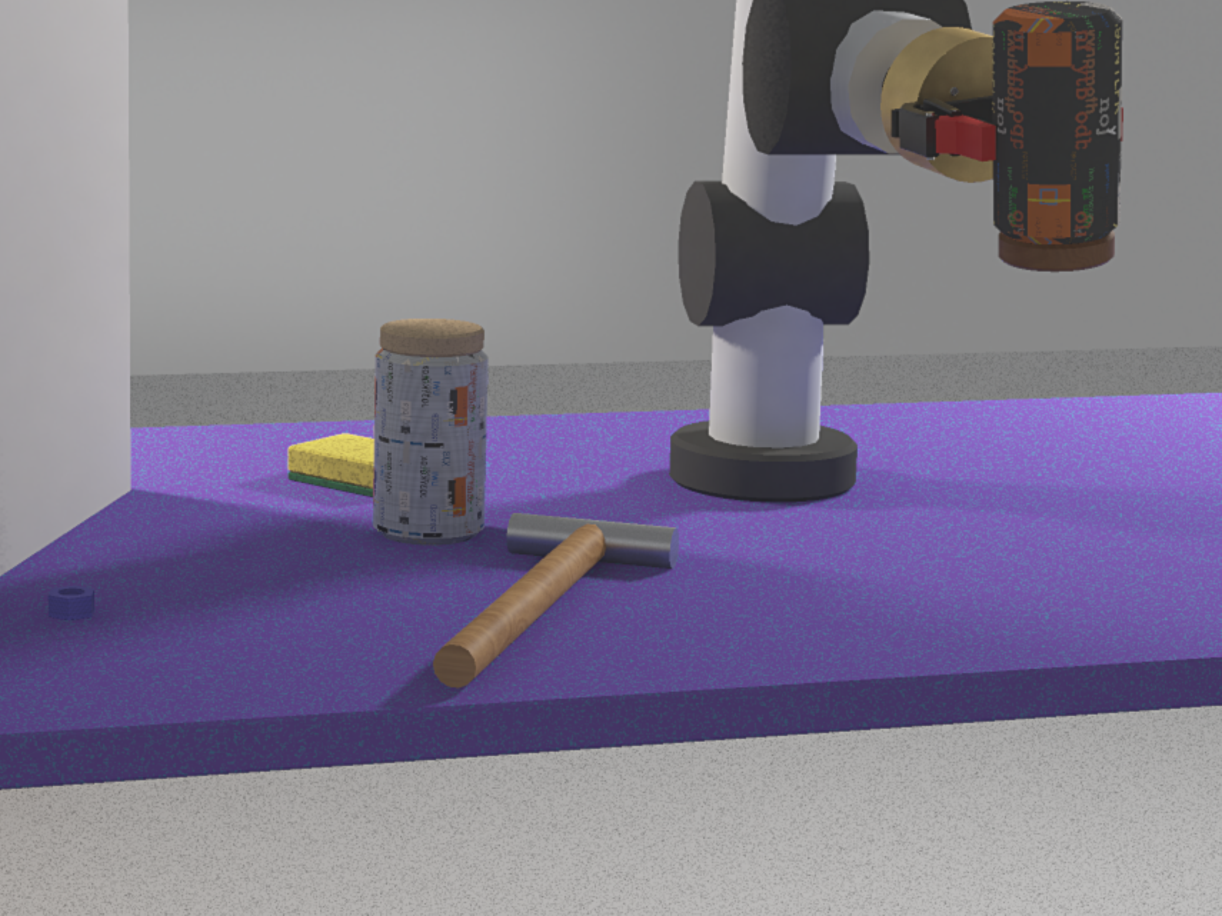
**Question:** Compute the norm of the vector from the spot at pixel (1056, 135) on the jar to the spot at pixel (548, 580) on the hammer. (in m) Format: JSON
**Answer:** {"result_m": 0.42}

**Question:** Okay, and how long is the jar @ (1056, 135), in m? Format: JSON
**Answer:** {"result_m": 0.14}

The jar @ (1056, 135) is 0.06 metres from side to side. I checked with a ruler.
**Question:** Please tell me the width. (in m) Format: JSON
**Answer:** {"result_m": 0.06}

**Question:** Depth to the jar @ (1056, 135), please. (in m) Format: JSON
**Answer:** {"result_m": 1.28}

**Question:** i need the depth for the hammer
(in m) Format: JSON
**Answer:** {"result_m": 1.48}

